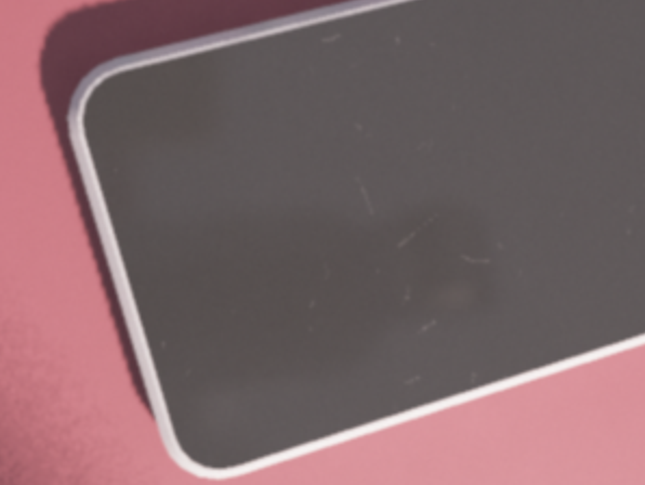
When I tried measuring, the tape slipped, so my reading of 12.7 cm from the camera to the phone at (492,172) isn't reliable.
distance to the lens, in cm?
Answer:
Its depth is about 15.4 cm.
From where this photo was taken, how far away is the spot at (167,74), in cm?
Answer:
About 14.1 cm from the camera.
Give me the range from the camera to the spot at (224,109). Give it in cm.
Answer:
About 14.4 cm.
